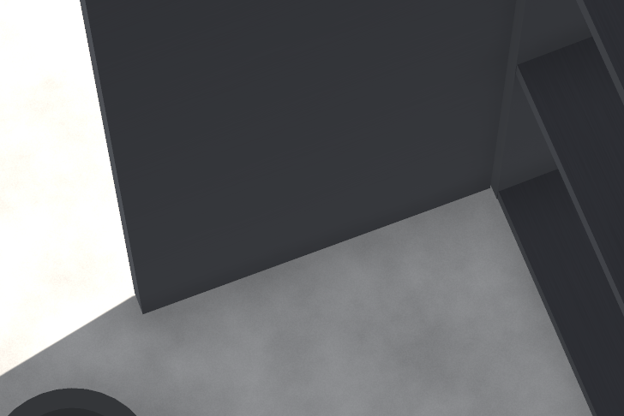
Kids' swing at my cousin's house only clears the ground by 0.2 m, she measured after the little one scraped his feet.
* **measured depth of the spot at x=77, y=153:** 2.1 m
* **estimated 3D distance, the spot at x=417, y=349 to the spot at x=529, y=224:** 0.1 m
